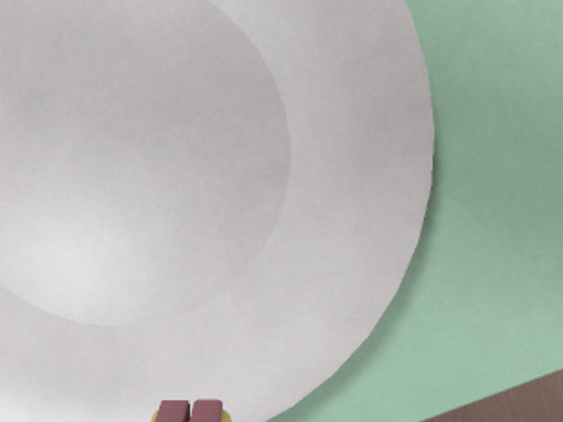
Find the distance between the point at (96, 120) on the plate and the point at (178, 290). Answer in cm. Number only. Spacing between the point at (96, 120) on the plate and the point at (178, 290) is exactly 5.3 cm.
5.3
